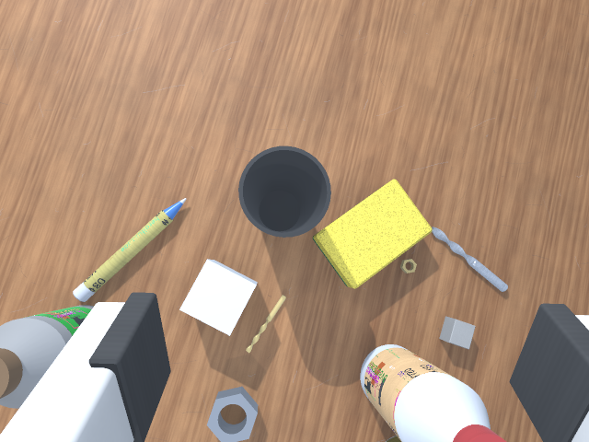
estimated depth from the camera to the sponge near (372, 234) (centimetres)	34.9
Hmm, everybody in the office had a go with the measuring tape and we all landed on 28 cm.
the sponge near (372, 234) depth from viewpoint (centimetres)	28
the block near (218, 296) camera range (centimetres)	25.5
